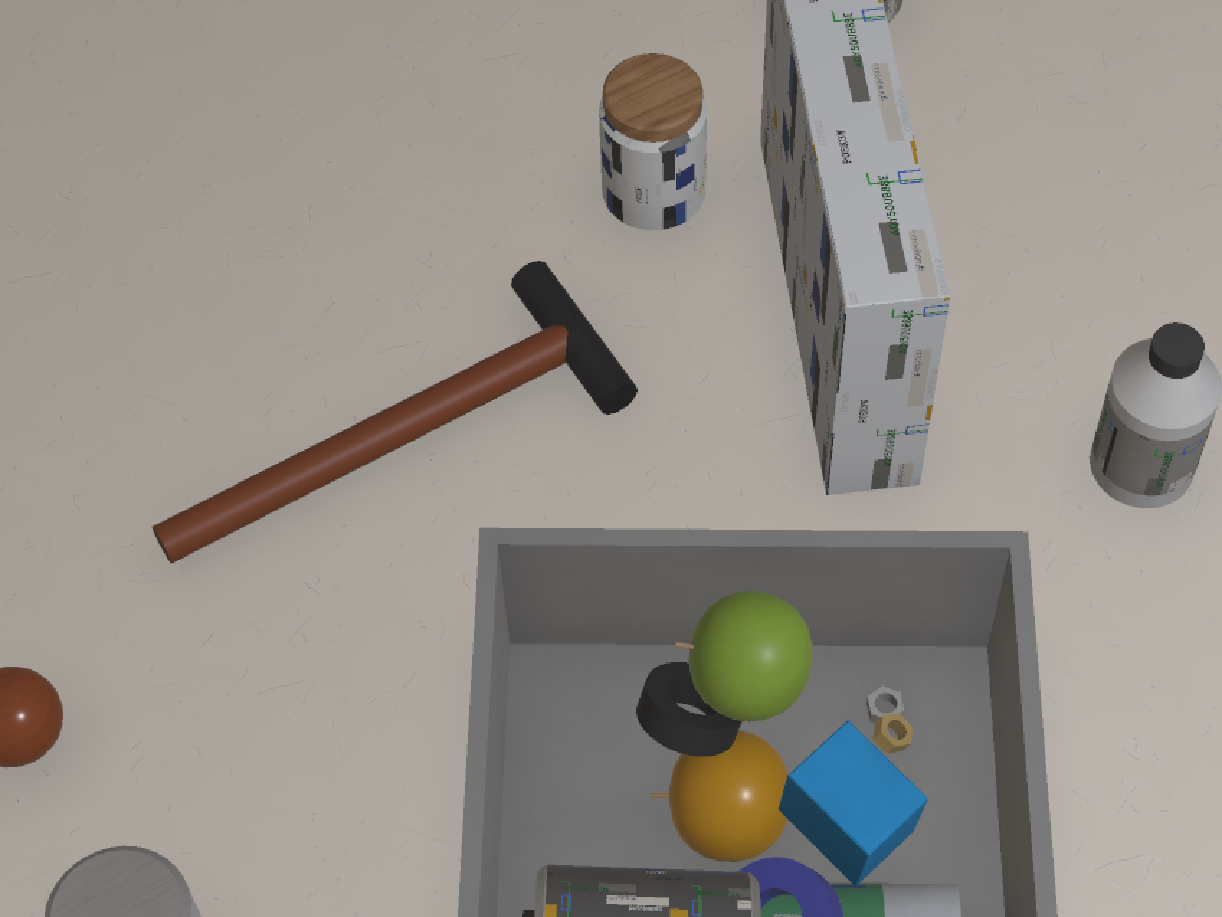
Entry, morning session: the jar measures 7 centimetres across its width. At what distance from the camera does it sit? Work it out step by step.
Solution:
Actual span = 7.0 cm, as given
Edge pixels: (600, 141), (705, 141)
Span in pixels = 705 - 600 = 105 px
Focal length ≈ 2490 px
Depth = focal length · actual span / span in pixels = 2490 · 7.0 / 105 = 166.0 cm
